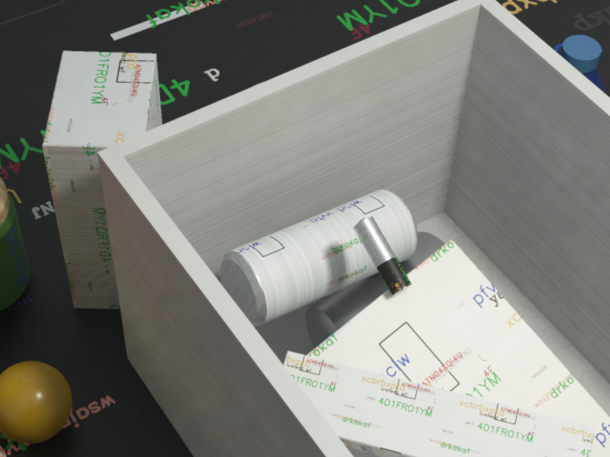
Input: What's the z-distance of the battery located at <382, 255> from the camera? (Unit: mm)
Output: Roughly 744 mm from the viewpoint.
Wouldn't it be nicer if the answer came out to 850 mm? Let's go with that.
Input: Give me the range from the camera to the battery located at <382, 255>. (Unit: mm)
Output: Maybe 744 mm.
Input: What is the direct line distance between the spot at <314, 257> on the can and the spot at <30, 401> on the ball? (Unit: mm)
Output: Roughly 215 mm in a straight line.
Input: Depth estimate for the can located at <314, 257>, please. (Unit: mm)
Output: 783 mm, roughly.
